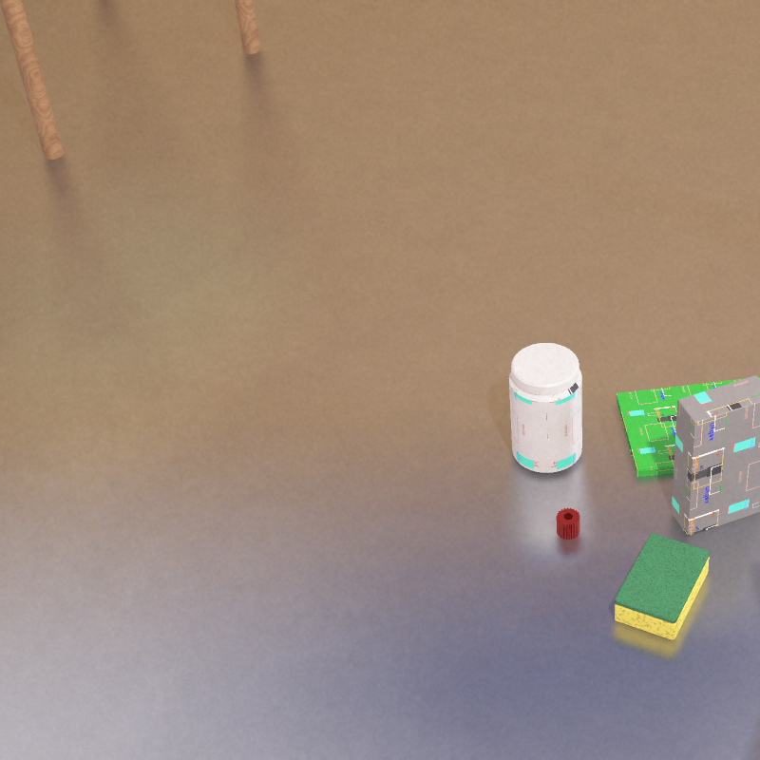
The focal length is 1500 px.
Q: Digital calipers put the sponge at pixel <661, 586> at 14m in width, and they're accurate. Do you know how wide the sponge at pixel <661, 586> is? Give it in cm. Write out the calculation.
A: 14m can't be right, so I'll go by the picture.
Distance ≈ 148.2 cm
Edge pixels: (631, 570), (693, 601)
Size in the image = √((693 − 631)² + (601 − 570)²) = 69 px
Physical size = distance × size in the image ÷ focal length = 148.2 × 69 ÷ 1500 = 6.8 cm
